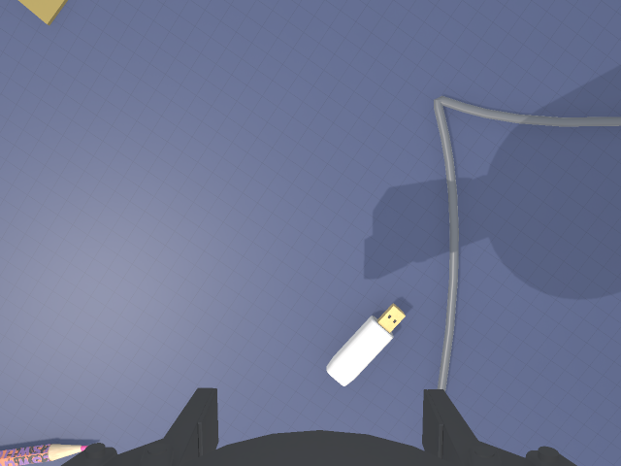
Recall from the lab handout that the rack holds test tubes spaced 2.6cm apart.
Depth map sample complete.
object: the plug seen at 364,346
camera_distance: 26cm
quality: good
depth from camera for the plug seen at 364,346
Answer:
26cm
